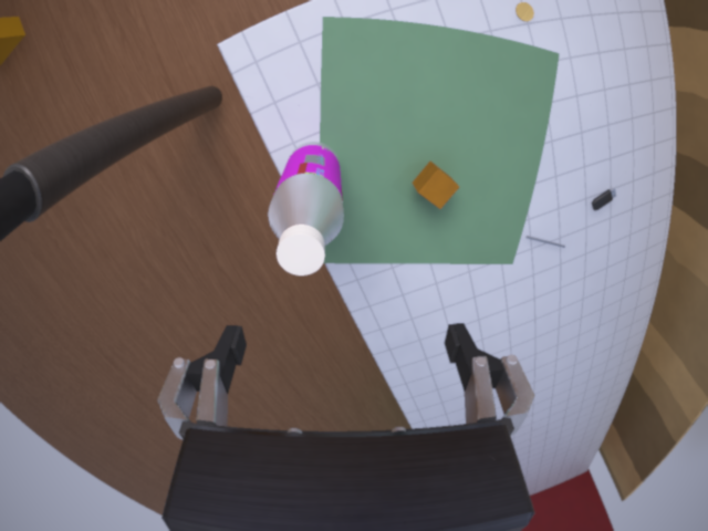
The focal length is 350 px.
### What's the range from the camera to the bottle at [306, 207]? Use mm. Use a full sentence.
The distance from the camera to the bottle at [306, 207] is 235 millimetres.

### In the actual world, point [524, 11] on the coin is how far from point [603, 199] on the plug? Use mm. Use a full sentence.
The vector from point [524, 11] on the coin to point [603, 199] on the plug has a length of 274 millimetres.

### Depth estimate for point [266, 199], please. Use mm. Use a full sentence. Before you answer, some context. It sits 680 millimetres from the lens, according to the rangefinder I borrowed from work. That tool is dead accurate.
Point [266, 199] has a depth from the camera of 680 millimetres.

